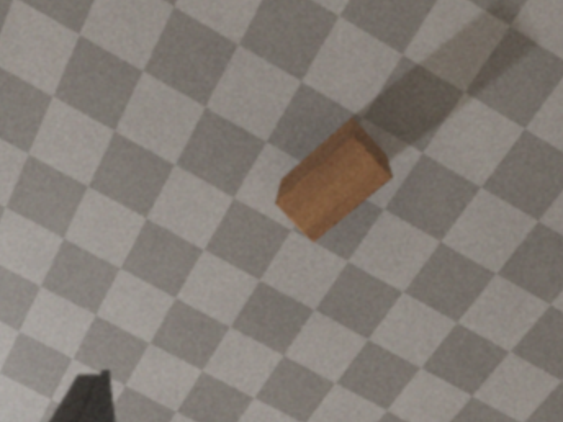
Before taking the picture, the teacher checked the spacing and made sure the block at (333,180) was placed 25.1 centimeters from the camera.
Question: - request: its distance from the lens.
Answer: 25.1 centimeters

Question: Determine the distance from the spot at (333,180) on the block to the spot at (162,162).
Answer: 8.5 centimeters

